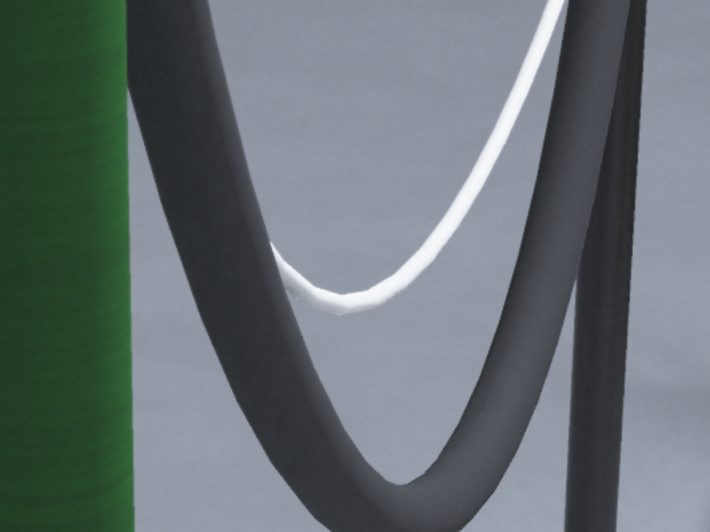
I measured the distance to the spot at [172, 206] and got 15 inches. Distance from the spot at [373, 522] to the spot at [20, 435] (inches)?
6 inches
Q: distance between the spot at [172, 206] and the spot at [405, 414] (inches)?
22 inches
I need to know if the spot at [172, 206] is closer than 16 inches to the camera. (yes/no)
yes
